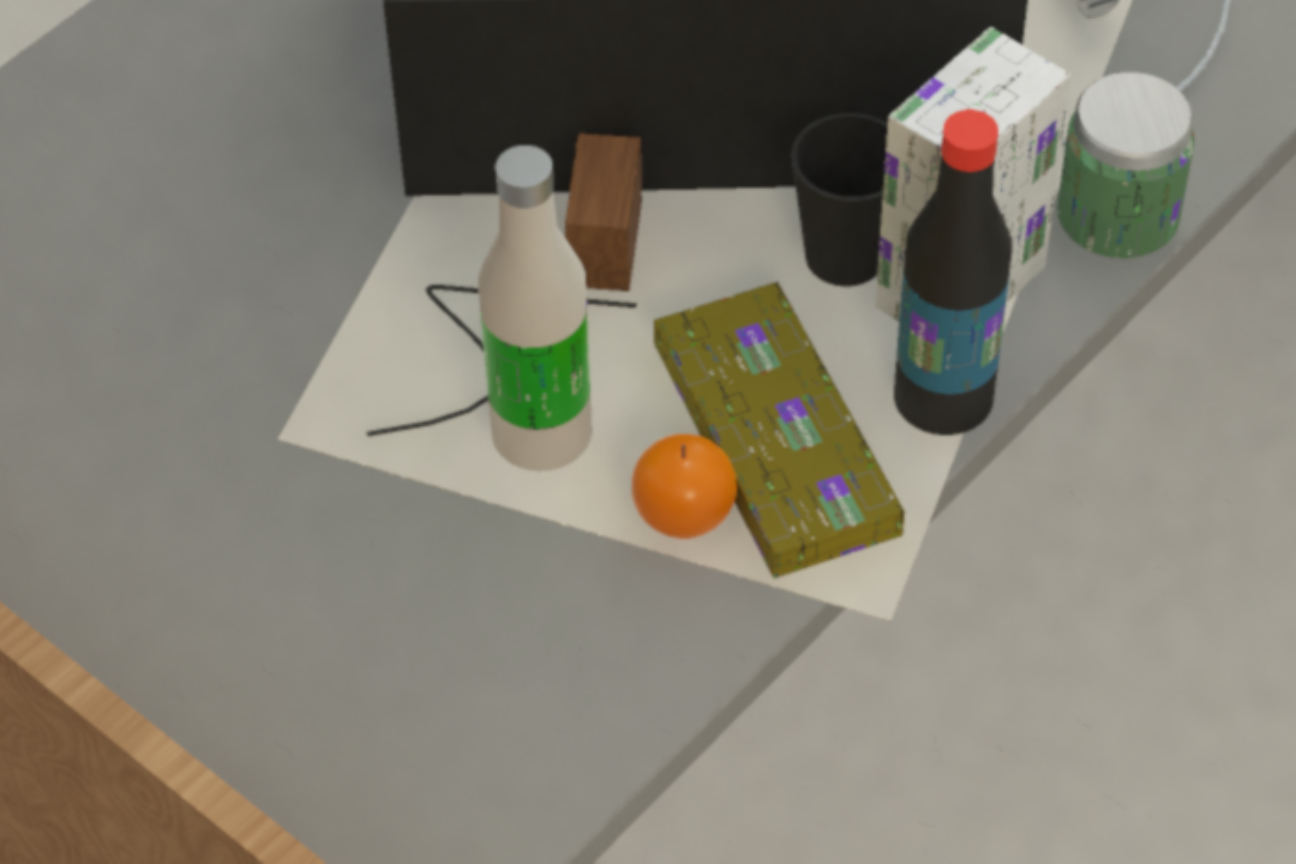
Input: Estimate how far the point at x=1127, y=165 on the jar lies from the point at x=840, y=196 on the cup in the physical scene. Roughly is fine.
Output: 17 cm
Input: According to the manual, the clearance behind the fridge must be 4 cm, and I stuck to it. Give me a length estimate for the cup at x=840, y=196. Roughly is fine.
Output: 10 cm
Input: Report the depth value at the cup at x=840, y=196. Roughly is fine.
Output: 179 cm
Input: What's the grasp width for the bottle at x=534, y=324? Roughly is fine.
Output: 6 cm
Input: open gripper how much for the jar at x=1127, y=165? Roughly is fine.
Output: 7 cm
